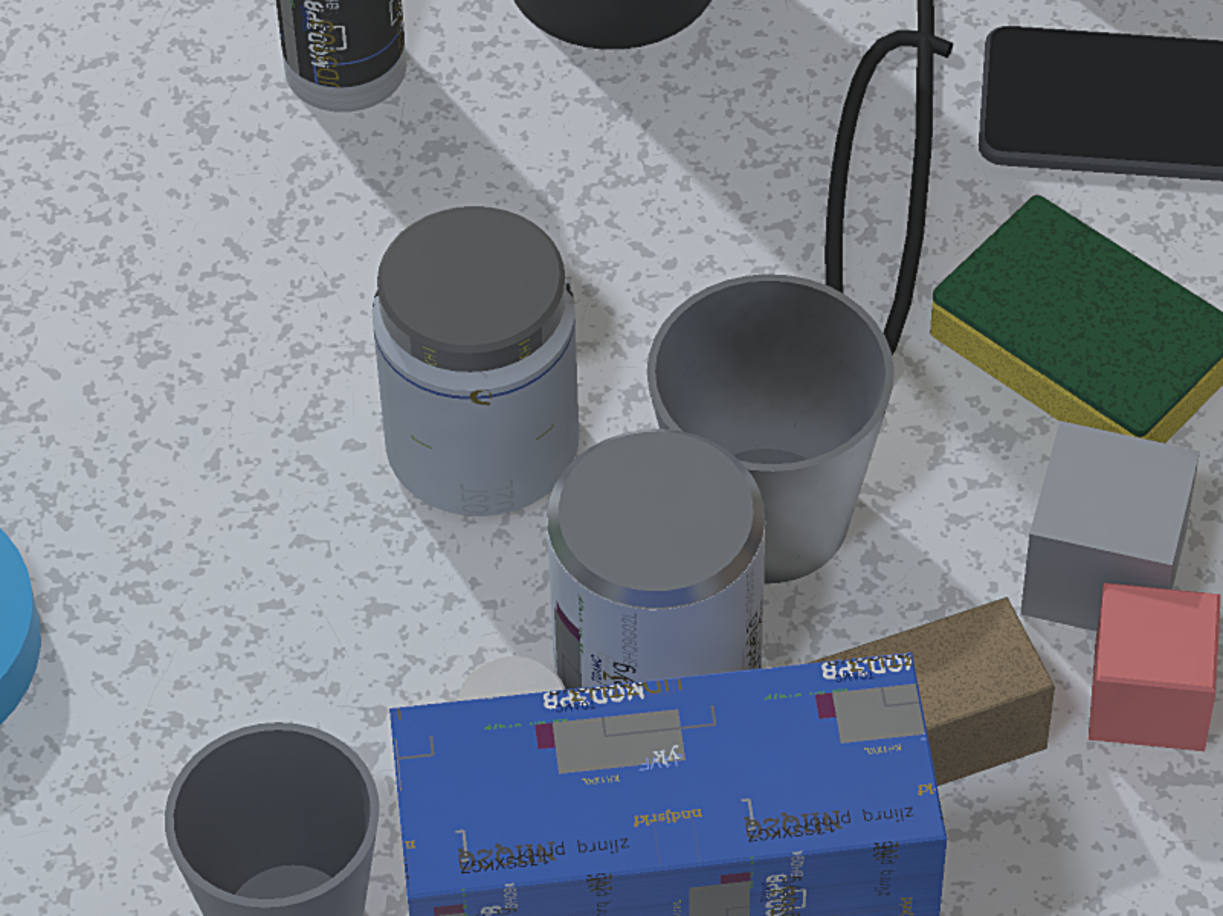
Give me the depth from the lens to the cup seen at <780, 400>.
Maybe 5 ft.
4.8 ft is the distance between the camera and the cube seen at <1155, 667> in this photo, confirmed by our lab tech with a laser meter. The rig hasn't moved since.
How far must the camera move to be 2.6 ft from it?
Going by the figure you gave, it's 2.2 ft.
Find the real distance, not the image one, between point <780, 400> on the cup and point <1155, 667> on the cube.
I get 0.6 ft.
